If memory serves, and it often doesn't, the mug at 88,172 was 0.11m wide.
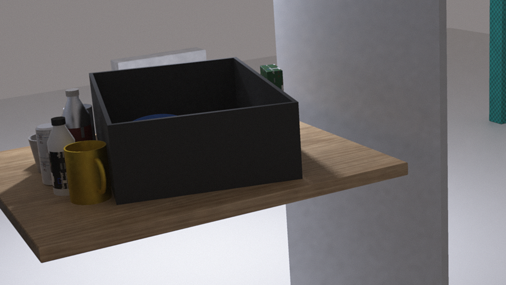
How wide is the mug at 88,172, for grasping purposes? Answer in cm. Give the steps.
Depth ≈ 184.2 cm
Opposite edges: (67, 175), (108, 170)
Size in pixels = √((108 - 67)² + (175 - 170)²) = 41 px
Focal length ≈ 890 px
Real size = depth × size in pixels / focal length = 184.2 × 41 / 890 = 8.5 cm
